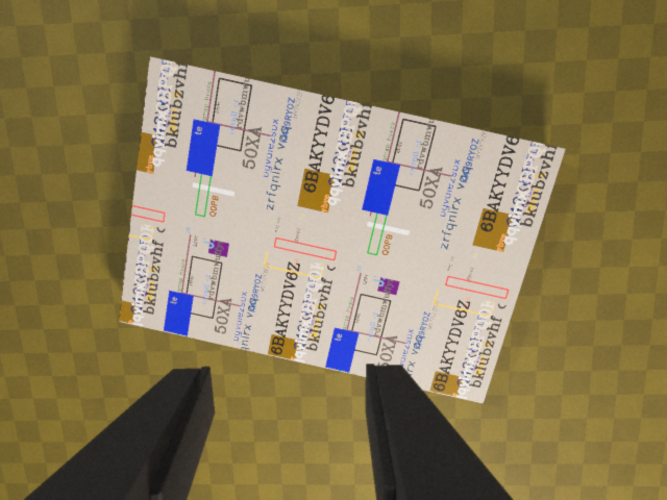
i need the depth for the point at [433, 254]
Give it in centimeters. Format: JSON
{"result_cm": 25.8}

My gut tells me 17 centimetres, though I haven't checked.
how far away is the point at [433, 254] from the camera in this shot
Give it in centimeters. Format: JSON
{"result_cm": 25.8}

